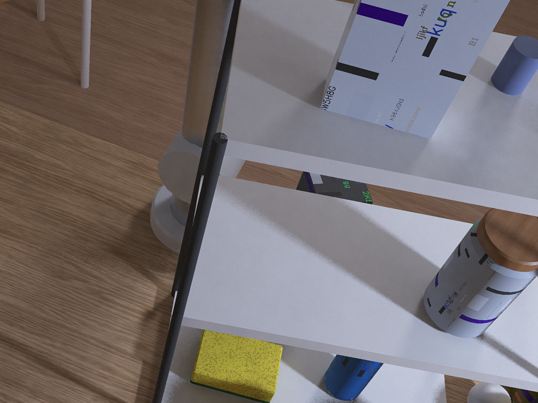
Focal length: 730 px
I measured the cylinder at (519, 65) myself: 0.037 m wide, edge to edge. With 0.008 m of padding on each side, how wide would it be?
0.053 m

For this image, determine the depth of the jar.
0.906 m

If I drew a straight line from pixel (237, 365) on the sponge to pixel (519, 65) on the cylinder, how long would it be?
0.728 m

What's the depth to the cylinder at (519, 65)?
0.782 m

